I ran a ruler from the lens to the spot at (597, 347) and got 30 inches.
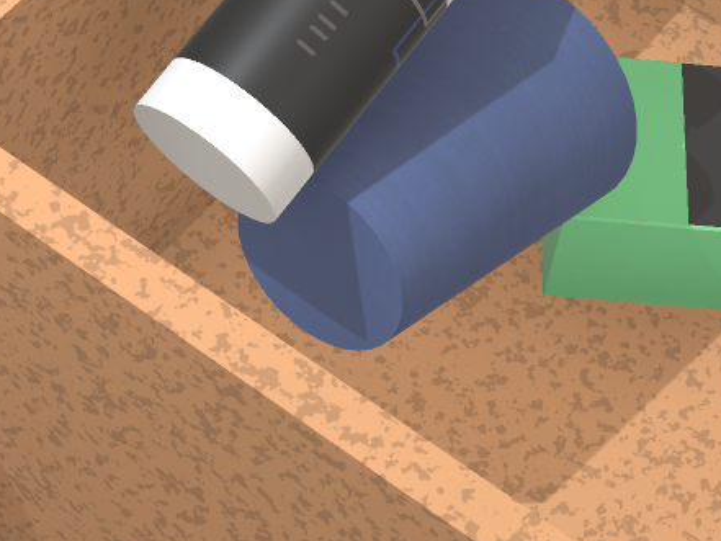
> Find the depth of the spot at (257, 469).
The camera is 22.5 inches from the spot at (257, 469).
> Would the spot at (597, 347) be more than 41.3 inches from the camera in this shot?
no
